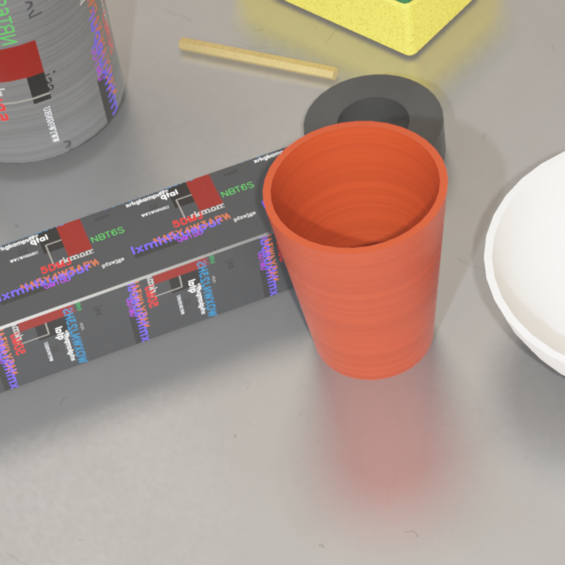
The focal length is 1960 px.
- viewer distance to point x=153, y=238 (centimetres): 80.7
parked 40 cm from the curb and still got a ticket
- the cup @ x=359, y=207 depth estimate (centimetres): 79.1
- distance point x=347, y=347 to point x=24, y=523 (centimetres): 14.4
